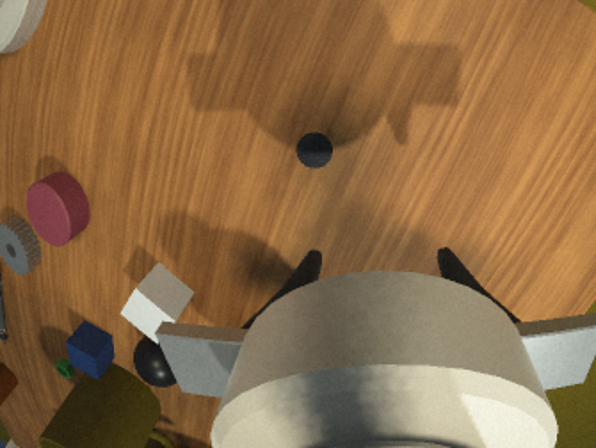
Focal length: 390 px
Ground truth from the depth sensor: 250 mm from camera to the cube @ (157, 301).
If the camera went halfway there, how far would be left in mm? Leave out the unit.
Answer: 125
